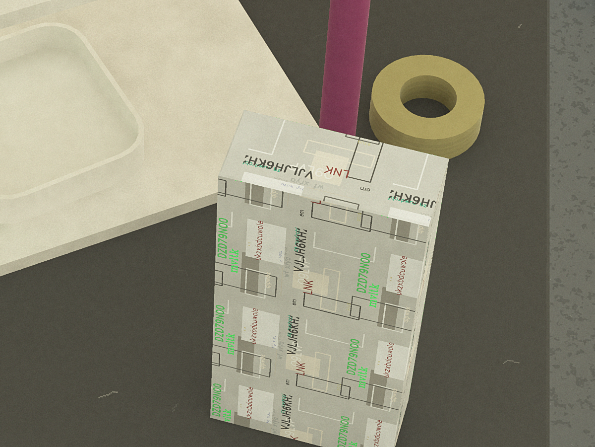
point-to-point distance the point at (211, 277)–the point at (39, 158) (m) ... 0.118
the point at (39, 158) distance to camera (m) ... 1.104
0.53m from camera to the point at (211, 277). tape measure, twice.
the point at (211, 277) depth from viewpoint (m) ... 0.53
